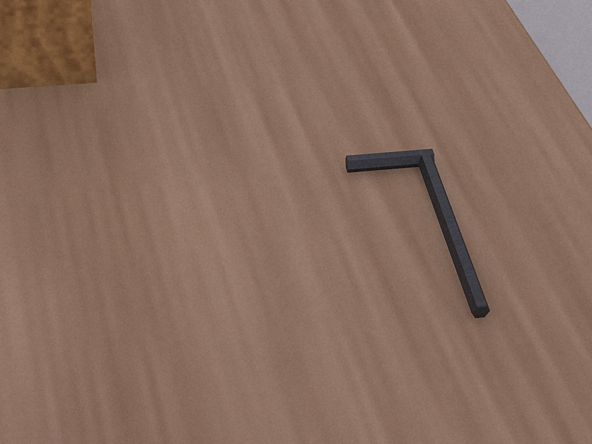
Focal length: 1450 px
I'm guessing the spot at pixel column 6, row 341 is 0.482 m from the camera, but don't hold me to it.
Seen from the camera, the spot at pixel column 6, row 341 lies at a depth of 0.345 m.
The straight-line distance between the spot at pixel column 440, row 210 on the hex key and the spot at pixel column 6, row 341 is 0.116 m.
